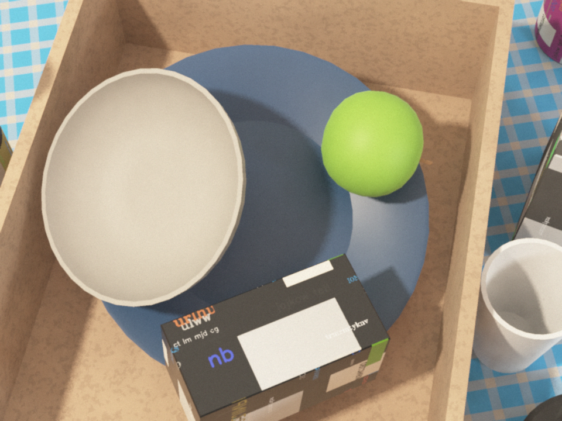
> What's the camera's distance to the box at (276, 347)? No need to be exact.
The range from the camera to the box at (276, 347) is 59 cm.
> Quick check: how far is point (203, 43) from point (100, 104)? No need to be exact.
Straight-line distance, point (203, 43) to point (100, 104): 17 cm.
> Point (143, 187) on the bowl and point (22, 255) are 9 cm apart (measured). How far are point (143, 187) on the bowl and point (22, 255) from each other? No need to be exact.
The 3D distance between point (143, 187) on the bowl and point (22, 255) comes to 9 cm.
